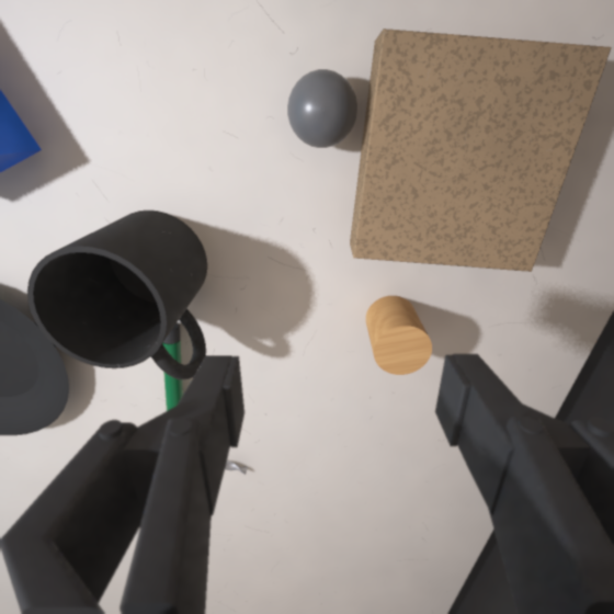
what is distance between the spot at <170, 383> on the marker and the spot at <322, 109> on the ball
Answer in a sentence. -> A straight line from the spot at <170, 383> on the marker to the spot at <322, 109> on the ball would be 23.5 centimetres long.
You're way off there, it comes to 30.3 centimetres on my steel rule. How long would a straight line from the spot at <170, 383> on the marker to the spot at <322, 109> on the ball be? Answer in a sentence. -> The distance from the spot at <170, 383> on the marker to the spot at <322, 109> on the ball is 30.3 centimetres.
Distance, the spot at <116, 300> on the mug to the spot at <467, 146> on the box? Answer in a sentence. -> As the crow flies, the spot at <116, 300> on the mug to the spot at <467, 146> on the box is 31.9 centimetres.
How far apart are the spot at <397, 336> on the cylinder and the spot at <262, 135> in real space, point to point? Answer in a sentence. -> The direct distance between the spot at <397, 336> on the cylinder and the spot at <262, 135> works out to 20 centimetres.
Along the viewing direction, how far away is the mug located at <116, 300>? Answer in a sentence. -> Relative to the camera, the mug located at <116, 300> sits at a depth of 34.8 centimetres.
